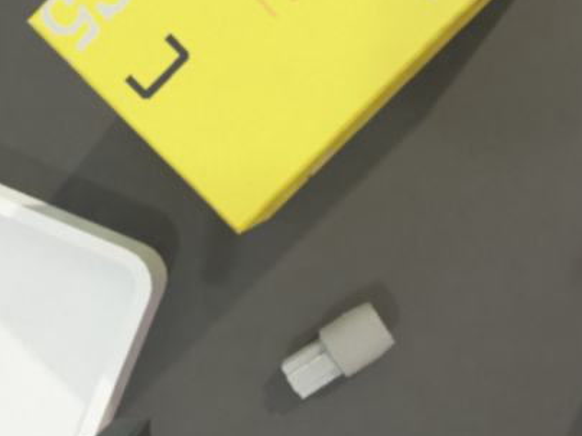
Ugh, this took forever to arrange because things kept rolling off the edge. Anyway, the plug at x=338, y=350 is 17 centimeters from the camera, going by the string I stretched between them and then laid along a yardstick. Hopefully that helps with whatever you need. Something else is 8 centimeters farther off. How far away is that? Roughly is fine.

It works out to 25 centimeters.

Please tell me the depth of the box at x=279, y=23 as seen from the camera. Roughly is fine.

Depth: 11 centimeters.

